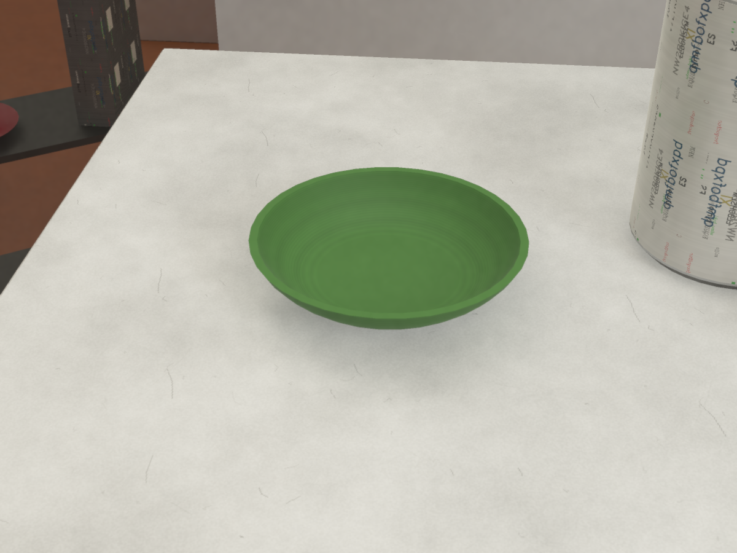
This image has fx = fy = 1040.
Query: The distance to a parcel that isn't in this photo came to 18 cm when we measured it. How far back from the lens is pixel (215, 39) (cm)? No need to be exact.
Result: 269
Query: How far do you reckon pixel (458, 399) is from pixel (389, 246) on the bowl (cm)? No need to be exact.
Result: 8
